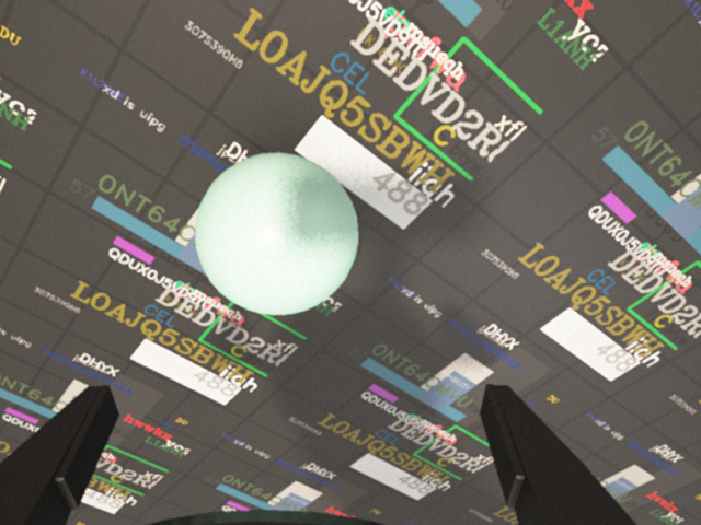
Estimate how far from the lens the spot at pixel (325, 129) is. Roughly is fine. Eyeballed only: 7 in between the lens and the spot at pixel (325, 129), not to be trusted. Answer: 9 in.
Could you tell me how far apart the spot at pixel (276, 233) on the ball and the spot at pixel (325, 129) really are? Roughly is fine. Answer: 3 in.
